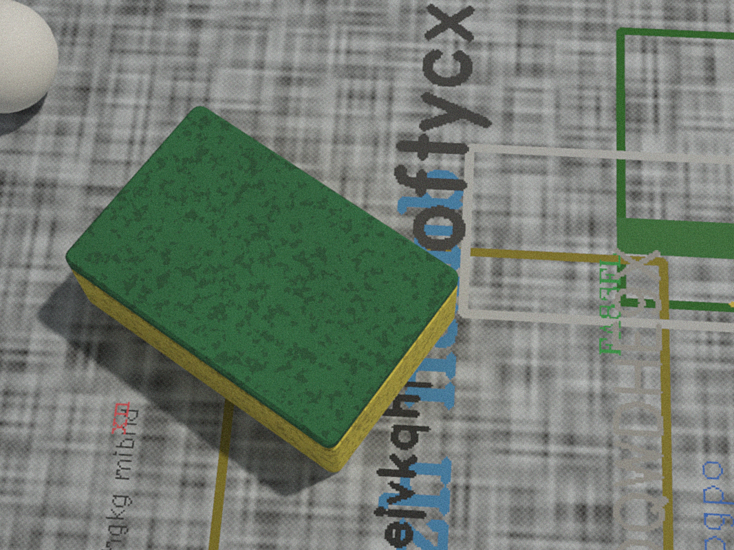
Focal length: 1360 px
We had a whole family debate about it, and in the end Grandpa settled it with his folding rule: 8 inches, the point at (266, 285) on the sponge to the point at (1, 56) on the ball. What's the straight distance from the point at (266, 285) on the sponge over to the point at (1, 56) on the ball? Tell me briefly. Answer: According to the information above, 8 inches.
